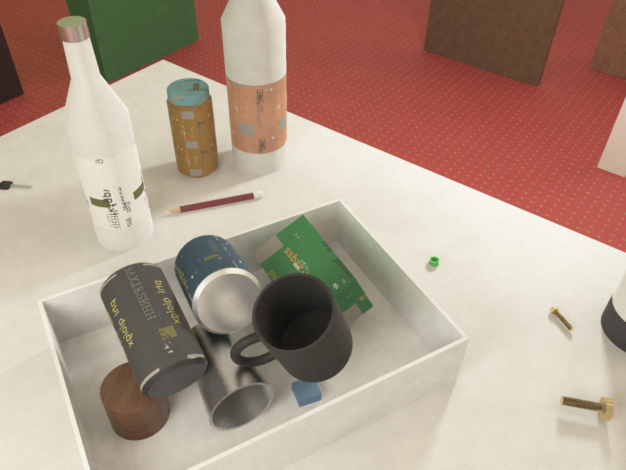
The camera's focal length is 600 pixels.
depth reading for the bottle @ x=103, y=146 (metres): 0.704
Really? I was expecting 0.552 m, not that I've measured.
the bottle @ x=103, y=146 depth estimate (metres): 0.704
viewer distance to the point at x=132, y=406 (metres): 0.58
